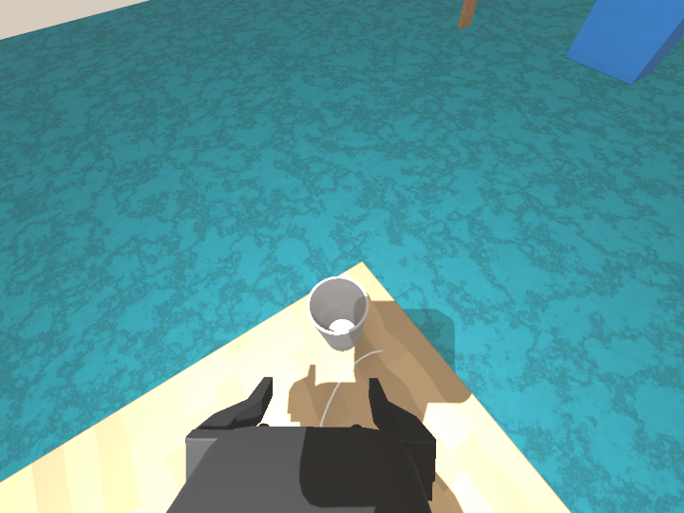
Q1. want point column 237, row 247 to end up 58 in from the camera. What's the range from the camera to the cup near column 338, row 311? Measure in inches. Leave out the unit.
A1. 15.8

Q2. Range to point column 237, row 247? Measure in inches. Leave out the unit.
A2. 54.9

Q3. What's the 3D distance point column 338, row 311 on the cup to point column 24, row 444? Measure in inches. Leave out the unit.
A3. 54

